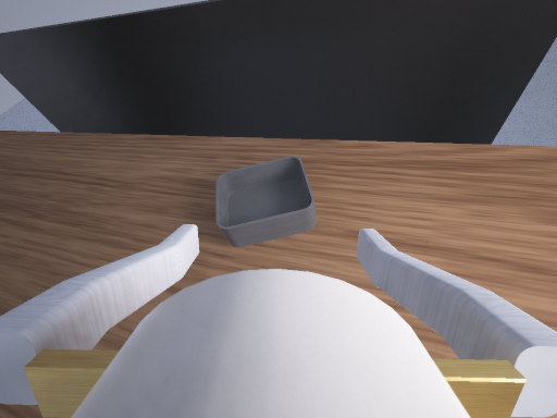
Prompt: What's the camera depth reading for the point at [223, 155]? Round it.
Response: Around 44 cm.

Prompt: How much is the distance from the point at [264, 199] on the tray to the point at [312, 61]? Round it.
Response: Around 50 cm.

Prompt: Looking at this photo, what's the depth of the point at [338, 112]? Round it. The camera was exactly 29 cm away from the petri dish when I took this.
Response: Around 76 cm.

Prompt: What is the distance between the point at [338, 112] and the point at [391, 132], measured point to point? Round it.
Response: Around 17 cm.

